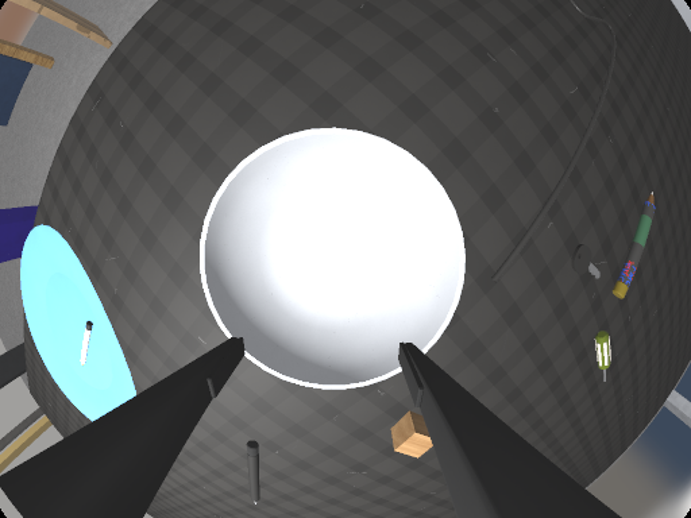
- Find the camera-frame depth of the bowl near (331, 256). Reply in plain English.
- Roughly 159 millimeters from the viewpoint.
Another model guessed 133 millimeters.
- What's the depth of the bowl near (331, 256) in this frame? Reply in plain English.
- 159 millimeters from the camera.
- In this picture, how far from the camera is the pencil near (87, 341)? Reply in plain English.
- 176 millimeters from the camera.
